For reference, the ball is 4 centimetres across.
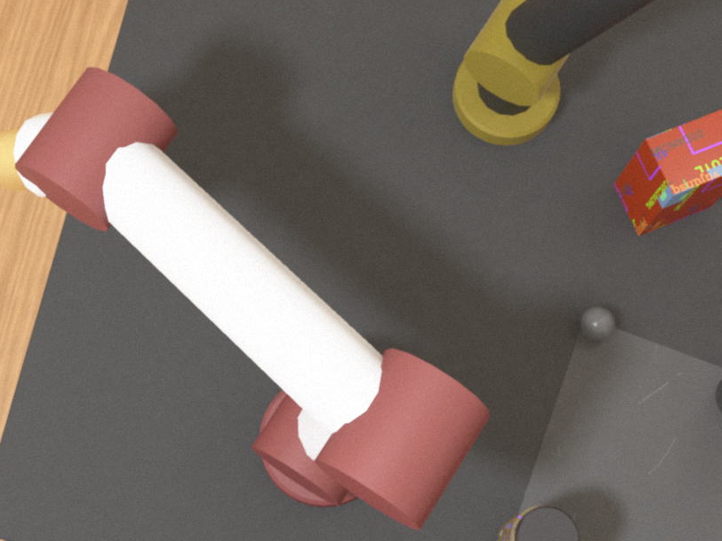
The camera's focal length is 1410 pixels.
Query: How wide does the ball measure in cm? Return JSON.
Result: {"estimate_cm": 4}
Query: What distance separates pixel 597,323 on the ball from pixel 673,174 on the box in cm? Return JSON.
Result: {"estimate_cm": 21}
